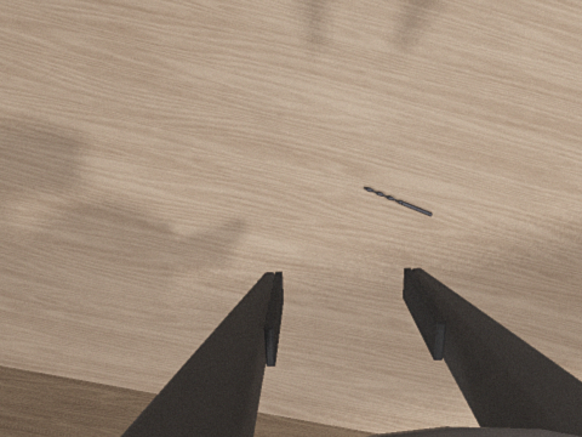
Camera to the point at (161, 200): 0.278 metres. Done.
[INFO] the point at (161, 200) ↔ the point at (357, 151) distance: 0.147 metres
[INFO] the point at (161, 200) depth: 0.278 metres
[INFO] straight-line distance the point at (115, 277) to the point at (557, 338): 0.362 metres
